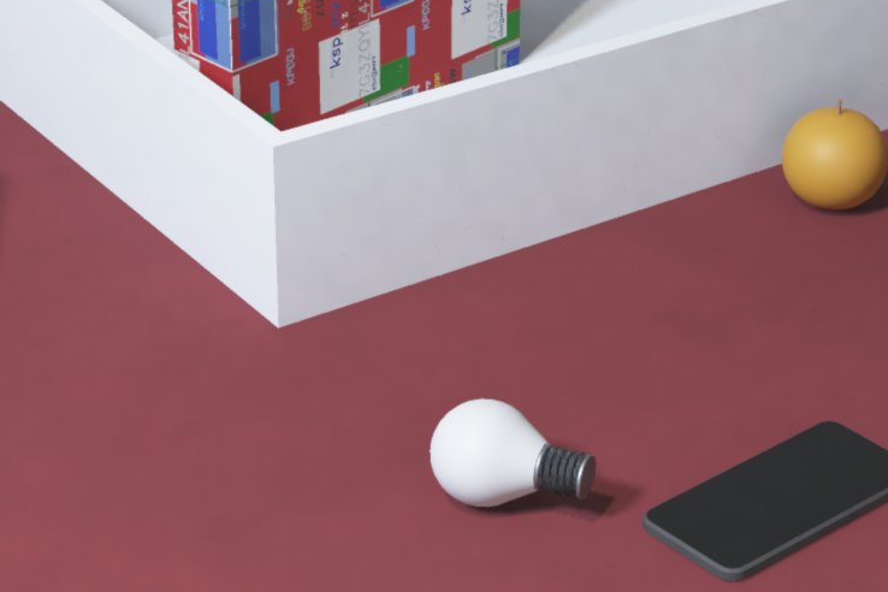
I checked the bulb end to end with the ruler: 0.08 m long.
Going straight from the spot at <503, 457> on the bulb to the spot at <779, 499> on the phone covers 0.15 m.
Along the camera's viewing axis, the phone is 1.53 m out.
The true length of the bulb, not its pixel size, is 0.08 m.
